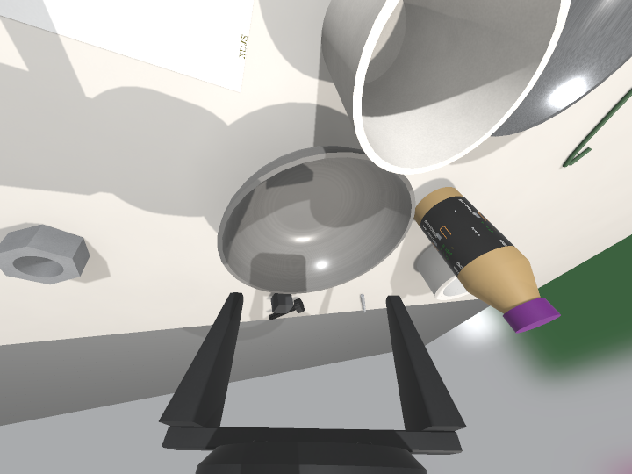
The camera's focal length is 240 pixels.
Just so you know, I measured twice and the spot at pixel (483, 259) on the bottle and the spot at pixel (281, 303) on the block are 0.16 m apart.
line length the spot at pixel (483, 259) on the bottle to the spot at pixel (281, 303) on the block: 0.16 m
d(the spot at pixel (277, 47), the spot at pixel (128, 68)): 0.055 m
